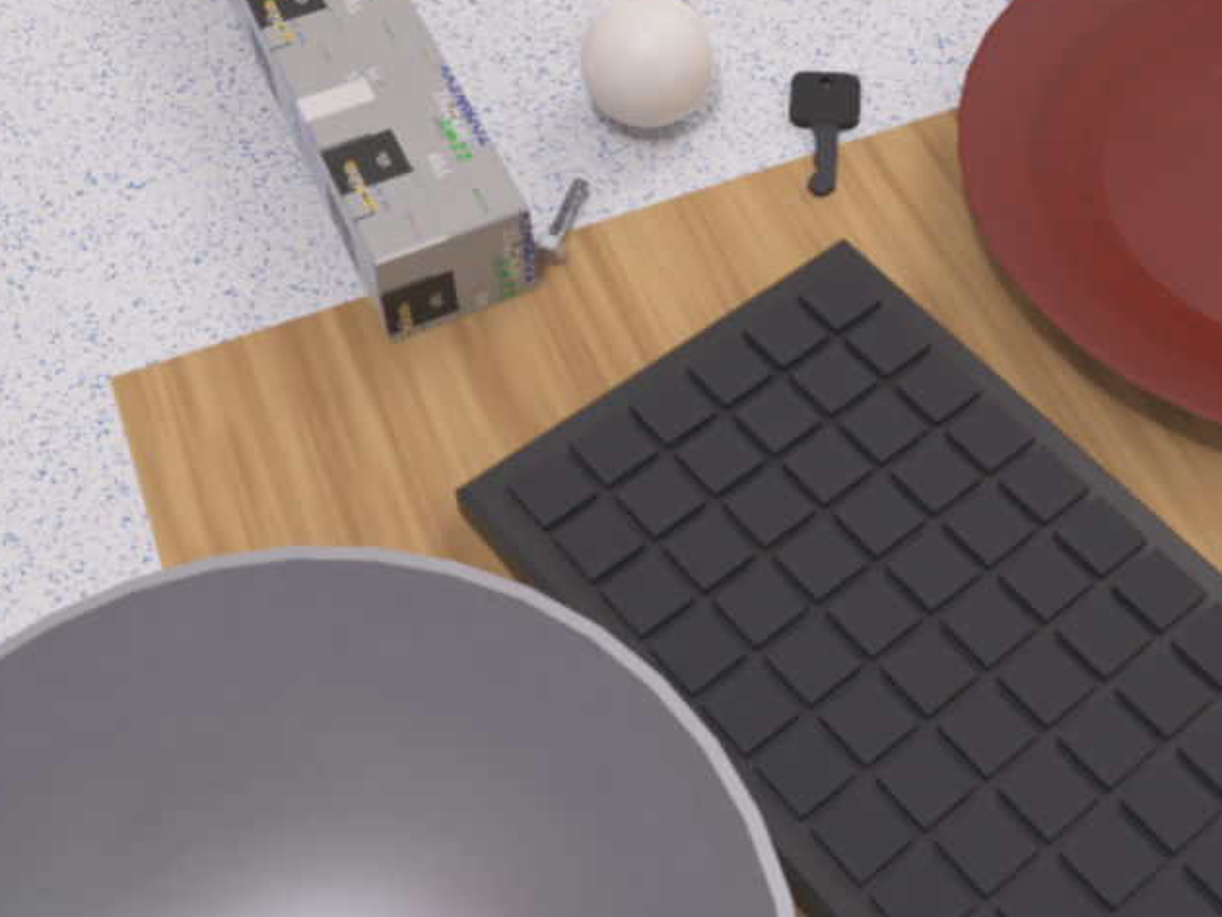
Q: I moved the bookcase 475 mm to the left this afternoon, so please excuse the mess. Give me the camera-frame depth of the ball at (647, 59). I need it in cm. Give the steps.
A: Actual size ≈ 3.9 cm
Edges: (599, 12), (694, 106)
Size in pixels = √((694 - 599)² + (106 - 12)²) = 134 px
Focal length ≈ 1960 px
Distance from the camera = focal length × actual size / size in pixels = 1960 × 3.9 / 134 = 57.0 cm
